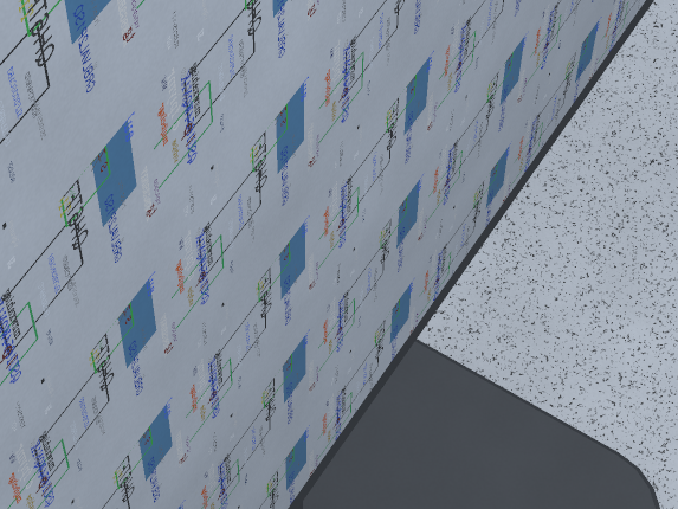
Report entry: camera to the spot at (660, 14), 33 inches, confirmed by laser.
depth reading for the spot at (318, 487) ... 28.4 inches.
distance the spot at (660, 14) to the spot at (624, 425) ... 7.2 inches.
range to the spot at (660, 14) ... 33 inches.
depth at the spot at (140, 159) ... 14.9 inches.
